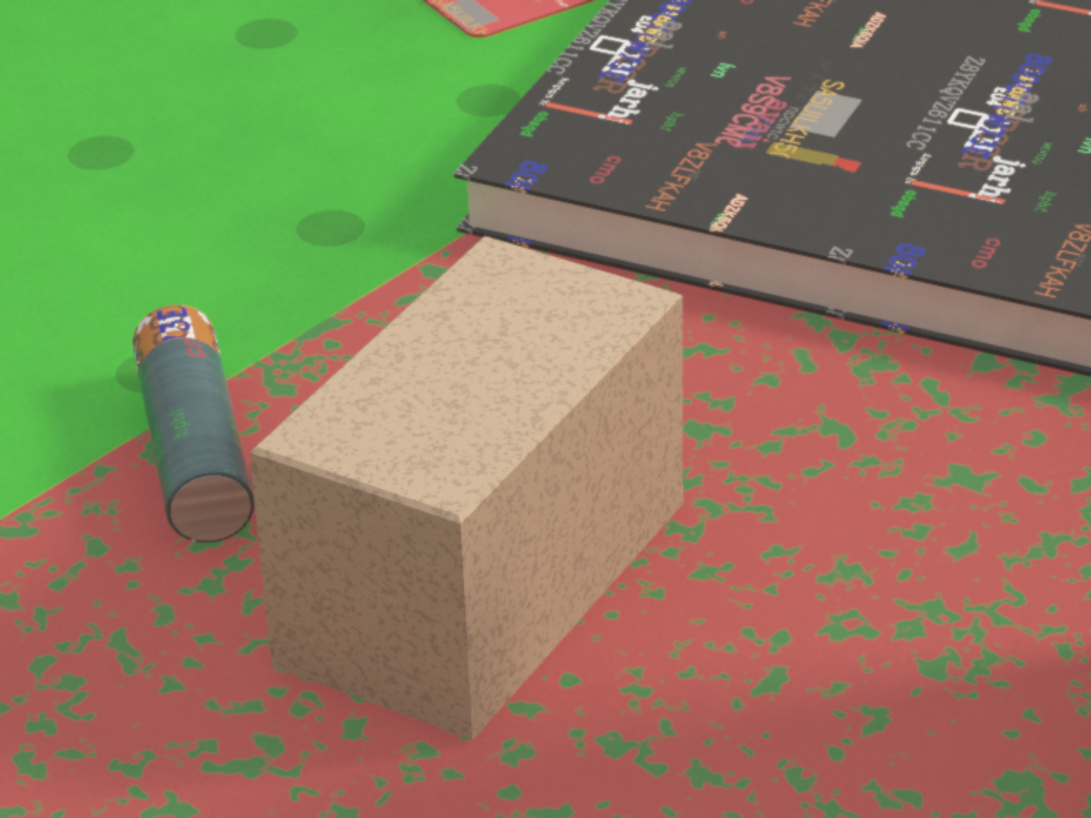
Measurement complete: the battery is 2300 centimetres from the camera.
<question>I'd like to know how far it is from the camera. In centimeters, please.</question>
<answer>I think there's been a mix-up: it looks like 53.3 centimetres, not 2300 centimetres.</answer>
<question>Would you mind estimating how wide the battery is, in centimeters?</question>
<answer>about 1.4 centimetres</answer>
